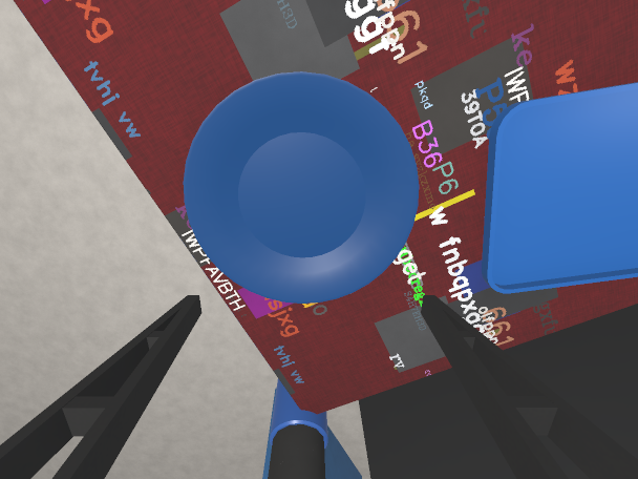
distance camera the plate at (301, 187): Around 33.3 cm.
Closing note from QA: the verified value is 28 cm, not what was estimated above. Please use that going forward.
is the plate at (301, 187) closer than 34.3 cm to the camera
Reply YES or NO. YES
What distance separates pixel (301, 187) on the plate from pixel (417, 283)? I get 15.8 cm.
